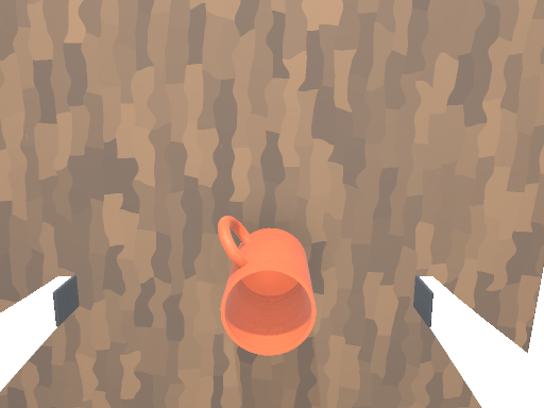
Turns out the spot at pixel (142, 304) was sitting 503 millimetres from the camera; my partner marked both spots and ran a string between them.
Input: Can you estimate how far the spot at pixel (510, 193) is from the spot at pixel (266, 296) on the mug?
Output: Around 277 millimetres
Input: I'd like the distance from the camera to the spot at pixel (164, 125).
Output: Around 463 millimetres
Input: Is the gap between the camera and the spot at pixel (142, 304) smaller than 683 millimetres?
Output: Yes
